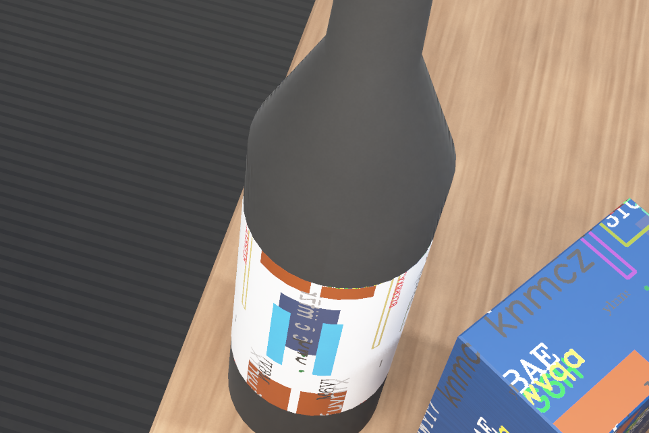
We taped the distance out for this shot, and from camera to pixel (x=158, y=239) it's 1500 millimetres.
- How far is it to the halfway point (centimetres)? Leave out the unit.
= 75
